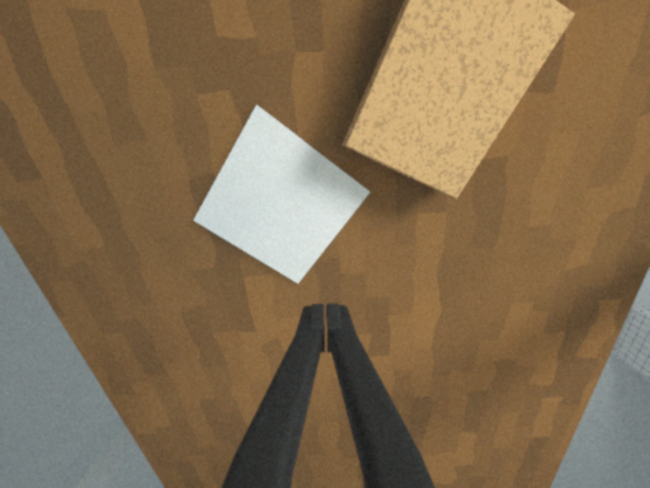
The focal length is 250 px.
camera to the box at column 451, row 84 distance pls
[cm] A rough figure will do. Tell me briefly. Looks like 15 centimeters.
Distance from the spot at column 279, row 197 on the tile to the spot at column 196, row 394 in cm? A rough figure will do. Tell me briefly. Looks like 25 centimeters.
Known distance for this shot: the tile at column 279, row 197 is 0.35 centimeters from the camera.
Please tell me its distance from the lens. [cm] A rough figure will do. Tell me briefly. I think there's been a mix-up: it looks like 20 centimeters, not 0.35 centimeters.
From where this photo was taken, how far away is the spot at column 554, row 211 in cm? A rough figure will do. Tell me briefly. Roughly 21 centimeters from the viewpoint.
